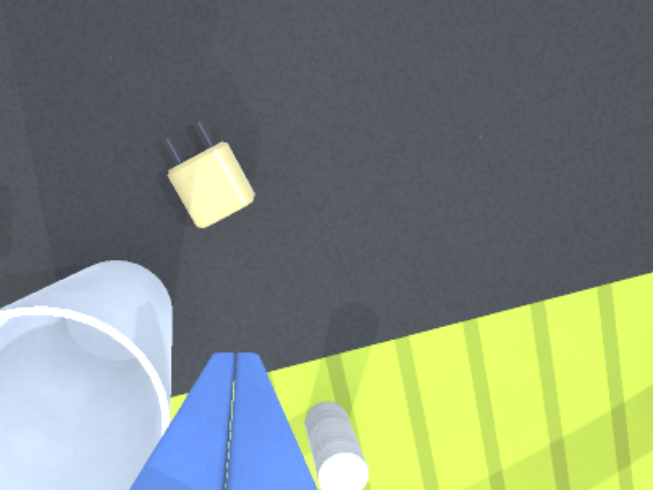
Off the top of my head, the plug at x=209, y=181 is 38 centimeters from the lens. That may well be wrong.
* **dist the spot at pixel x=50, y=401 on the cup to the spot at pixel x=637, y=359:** 36 centimeters
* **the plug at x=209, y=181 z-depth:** 23 centimeters
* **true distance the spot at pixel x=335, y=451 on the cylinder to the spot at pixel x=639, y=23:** 30 centimeters
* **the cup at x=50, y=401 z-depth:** 22 centimeters
